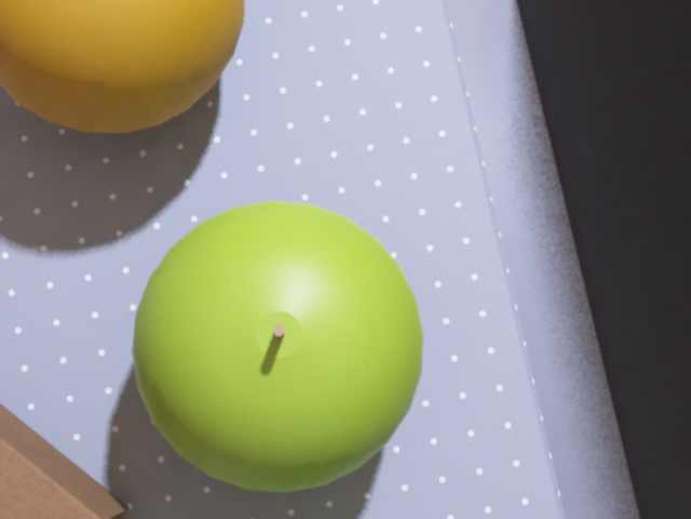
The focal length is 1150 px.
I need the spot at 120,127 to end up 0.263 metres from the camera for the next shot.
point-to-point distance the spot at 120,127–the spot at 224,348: 0.073 metres
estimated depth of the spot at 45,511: 0.268 metres
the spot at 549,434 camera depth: 1.162 metres
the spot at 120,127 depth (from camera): 0.296 metres
